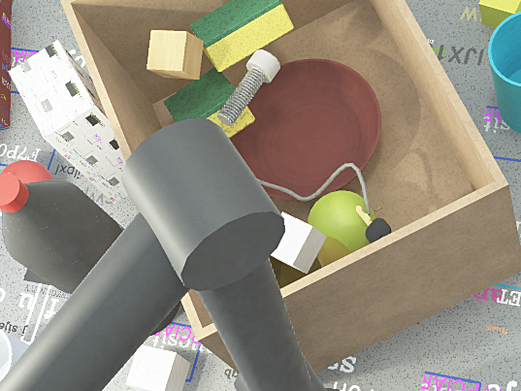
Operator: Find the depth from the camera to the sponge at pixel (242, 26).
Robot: ~112.3 cm
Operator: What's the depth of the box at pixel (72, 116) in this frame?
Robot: ~110.5 cm
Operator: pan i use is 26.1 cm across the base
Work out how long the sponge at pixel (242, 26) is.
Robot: ~9.3 cm
